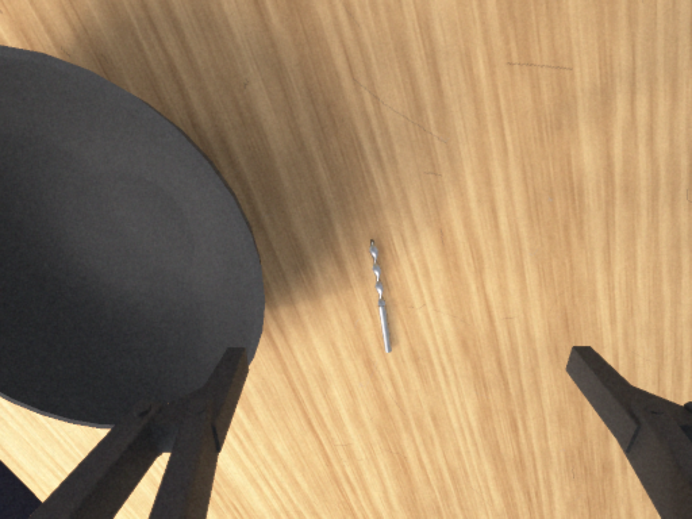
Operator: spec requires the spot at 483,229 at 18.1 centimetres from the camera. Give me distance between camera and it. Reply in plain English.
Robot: 18 centimetres, roughly.
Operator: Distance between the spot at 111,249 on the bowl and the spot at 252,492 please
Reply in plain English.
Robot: Just about 19.6 centimetres.
